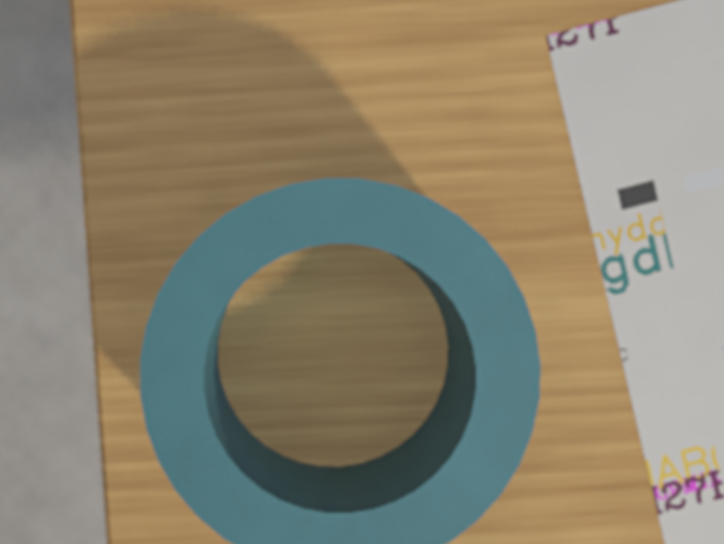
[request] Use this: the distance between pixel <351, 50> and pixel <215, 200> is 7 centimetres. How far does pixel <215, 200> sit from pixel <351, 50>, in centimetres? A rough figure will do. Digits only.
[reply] 7
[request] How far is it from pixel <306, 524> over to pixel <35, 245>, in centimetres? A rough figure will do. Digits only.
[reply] 102
